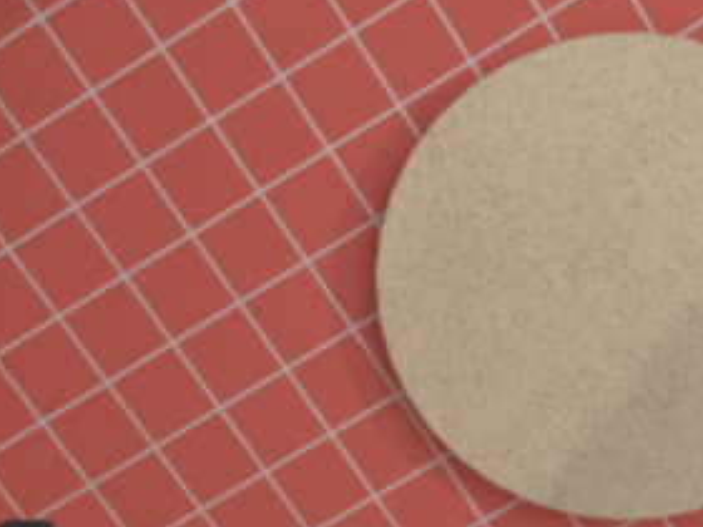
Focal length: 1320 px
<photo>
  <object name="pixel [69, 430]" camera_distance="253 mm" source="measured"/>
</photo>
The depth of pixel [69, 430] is 253 mm.
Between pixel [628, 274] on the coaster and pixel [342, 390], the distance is 56 mm.
